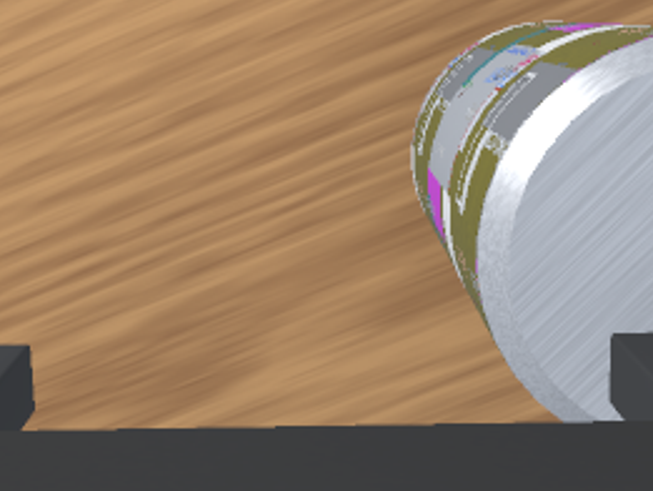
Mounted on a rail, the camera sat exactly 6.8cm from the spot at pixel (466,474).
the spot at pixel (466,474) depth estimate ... 6.8cm
